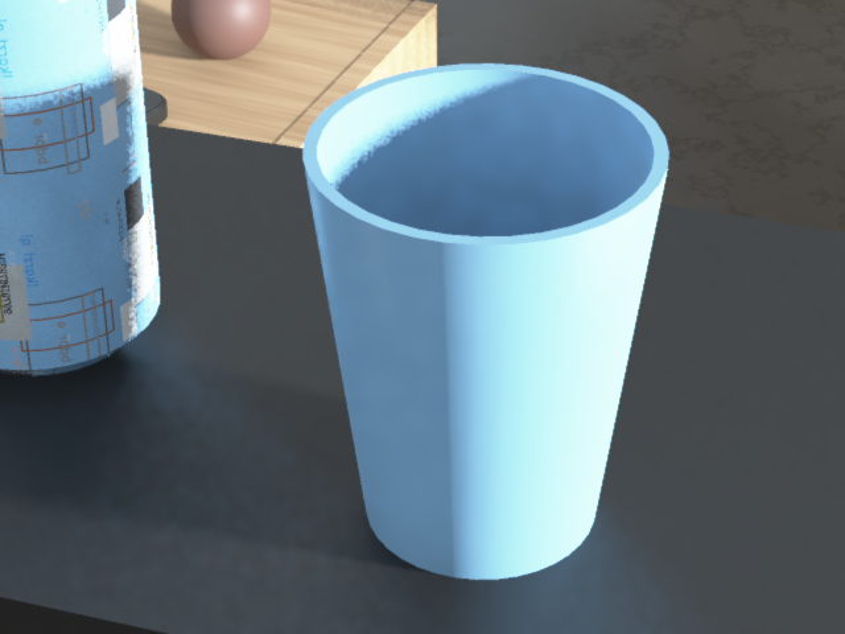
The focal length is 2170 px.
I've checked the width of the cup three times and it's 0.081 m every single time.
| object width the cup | 0.081 m. |
